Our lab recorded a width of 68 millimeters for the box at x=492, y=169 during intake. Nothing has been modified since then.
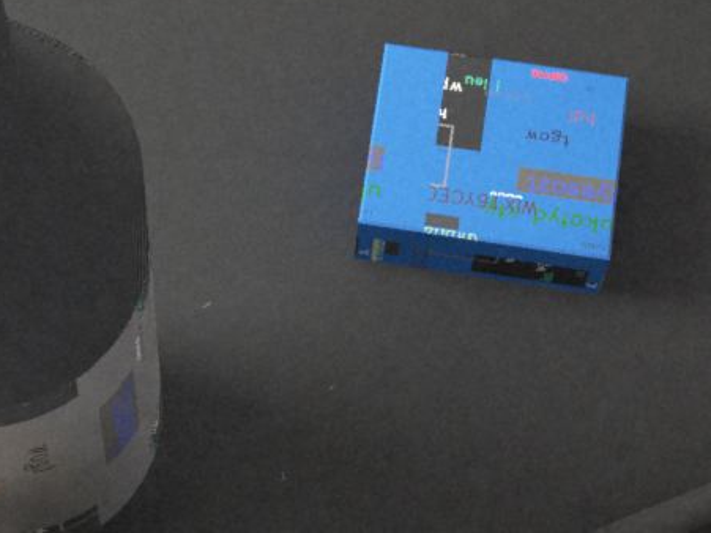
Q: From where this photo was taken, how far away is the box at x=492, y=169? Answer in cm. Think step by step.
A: Actual size: about 6.8 cm (as stated)
Edge pixels: (370, 151), (616, 186)
Size in the image = sqrt((616 - 370)^2 + (186 - 151)^2) = 248 px
Focal length: about 2510 px
Distance from the camera = focal length * actual size / size in the image = 2510 * 6.8 / 248 = 68.8 cm
